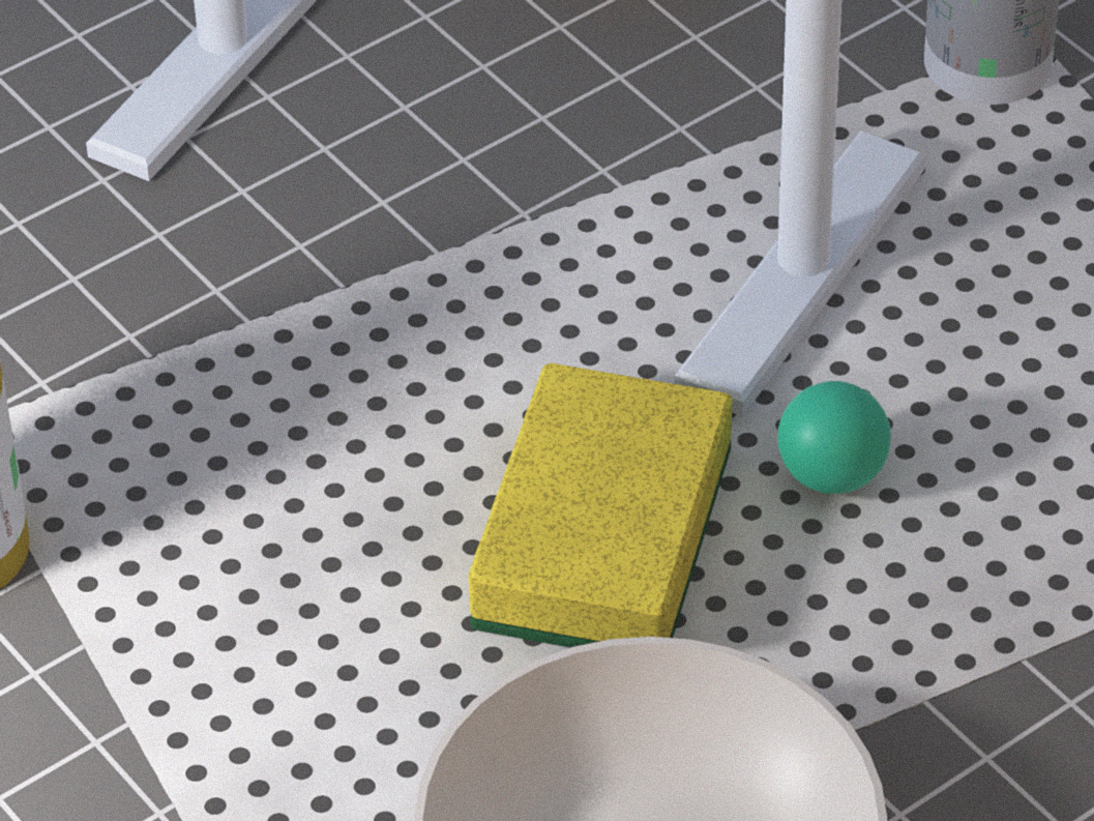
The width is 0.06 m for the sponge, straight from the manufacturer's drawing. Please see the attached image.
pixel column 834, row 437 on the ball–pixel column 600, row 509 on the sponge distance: 0.07 m
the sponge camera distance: 1.15 m
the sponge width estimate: 0.06 m
